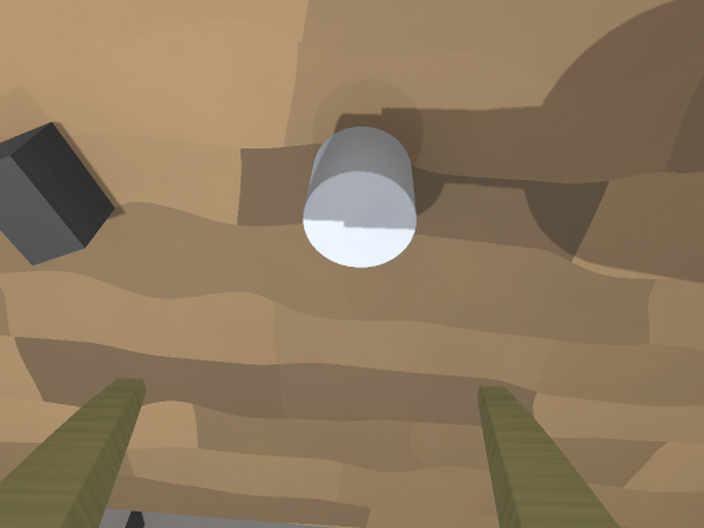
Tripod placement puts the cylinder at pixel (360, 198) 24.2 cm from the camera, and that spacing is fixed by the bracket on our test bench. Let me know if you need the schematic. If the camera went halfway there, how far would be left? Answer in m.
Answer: 0.121
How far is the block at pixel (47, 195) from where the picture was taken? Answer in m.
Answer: 0.262
